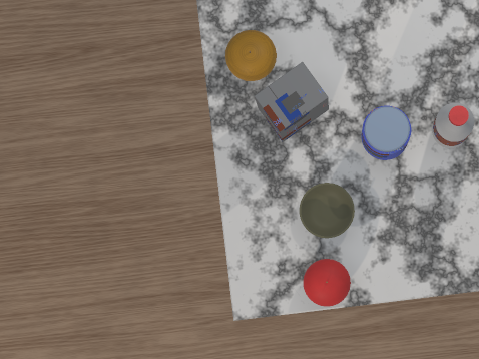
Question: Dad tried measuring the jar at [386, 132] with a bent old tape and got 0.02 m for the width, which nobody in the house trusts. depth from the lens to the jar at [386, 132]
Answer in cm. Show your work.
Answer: Physical size ≈ 7.6 cm
Opposite edges: (362, 133), (410, 133)
Size in pixels = 410 − 362 = 48 px
Focal length ≈ 2050 px
Depth = focal length × physical size / size in pixels = 2050 × 7.6 / 48 = 324.6 cm
